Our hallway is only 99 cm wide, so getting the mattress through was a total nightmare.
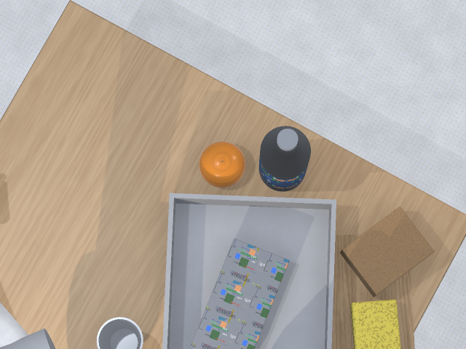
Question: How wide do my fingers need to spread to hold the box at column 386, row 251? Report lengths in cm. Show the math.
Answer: Distance: about 262.4 cm
Edges: (356, 274), (416, 229)
Size in the image = sqrt((416 - 356)^2 + (274 - 229)^2) = 75 px
Focal length: about 1680 px
Real size = distance * size in the image / focal length = 262.4 * 75 / 1680 = 11.7 cm
